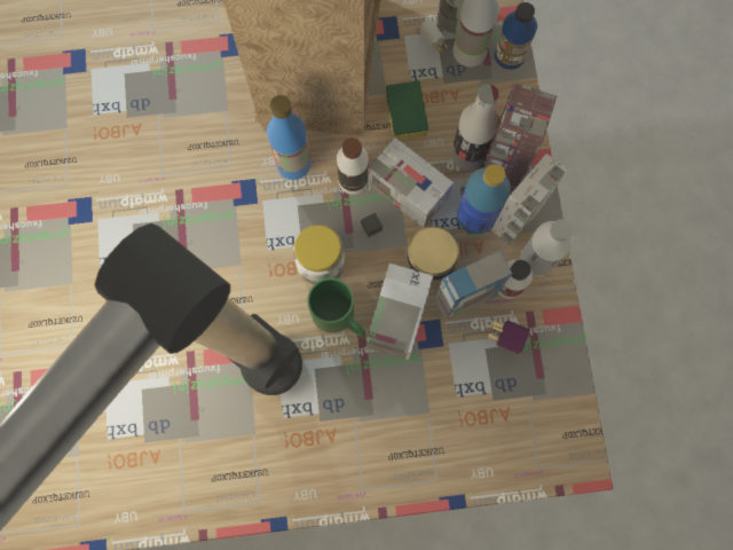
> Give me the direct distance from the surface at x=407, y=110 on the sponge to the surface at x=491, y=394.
My estimate is 0.496 m.
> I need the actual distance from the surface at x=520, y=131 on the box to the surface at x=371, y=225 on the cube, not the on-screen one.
Roughly 0.292 m in a straight line.
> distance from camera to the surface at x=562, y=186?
It's roughly 2.151 m from the lens.
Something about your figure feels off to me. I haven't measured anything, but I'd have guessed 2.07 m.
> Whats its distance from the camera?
Roughly 2.151 m.
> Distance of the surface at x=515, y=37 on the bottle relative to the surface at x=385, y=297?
Somewhere around 0.483 m.
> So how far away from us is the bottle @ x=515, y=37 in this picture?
Estimated at 1.34 m.
